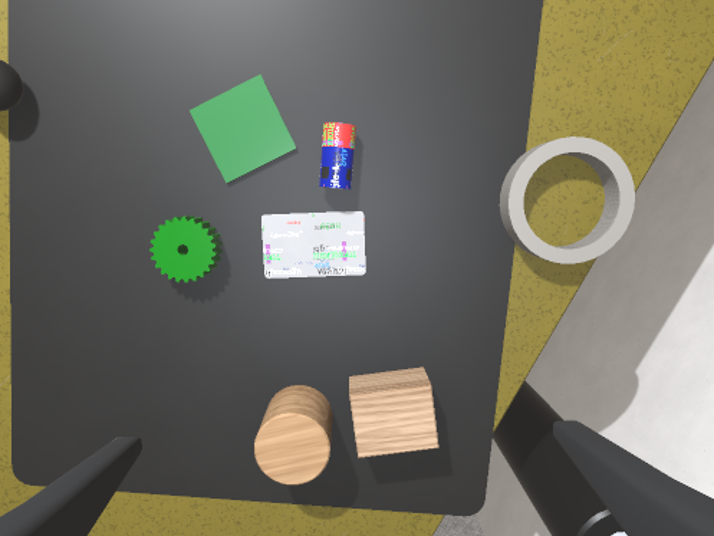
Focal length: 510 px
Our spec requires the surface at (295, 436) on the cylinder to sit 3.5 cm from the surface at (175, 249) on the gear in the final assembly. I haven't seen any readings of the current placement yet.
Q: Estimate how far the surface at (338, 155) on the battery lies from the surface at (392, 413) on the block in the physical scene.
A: 20.6 cm
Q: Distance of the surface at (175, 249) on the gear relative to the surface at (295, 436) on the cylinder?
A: 17.4 cm
